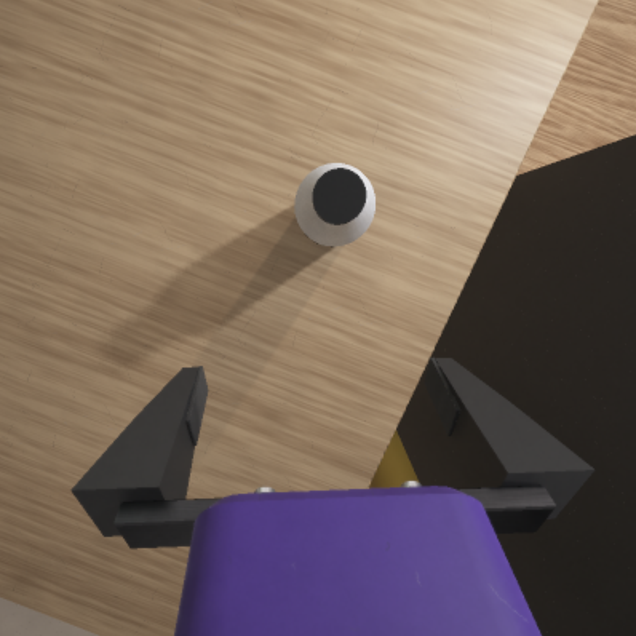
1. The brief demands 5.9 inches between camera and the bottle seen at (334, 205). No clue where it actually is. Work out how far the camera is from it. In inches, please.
7.8 inches.
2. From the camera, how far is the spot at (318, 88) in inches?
12.9 inches.
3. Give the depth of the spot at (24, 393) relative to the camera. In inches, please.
15.2 inches.
